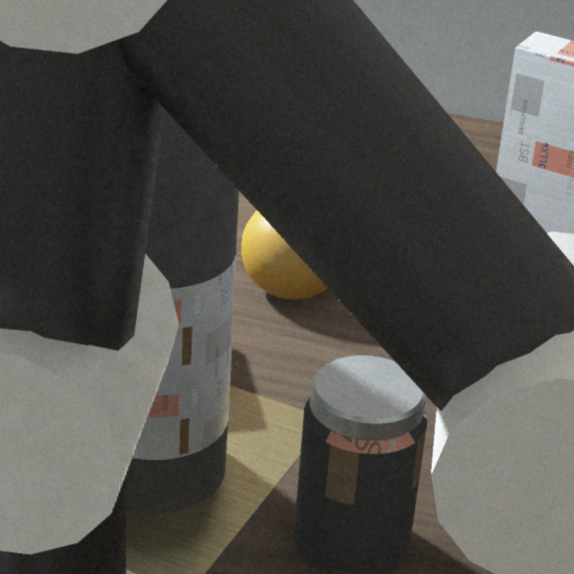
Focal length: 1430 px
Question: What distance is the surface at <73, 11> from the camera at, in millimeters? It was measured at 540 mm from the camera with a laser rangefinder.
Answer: 540 mm

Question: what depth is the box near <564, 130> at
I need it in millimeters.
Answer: approx. 1224 mm

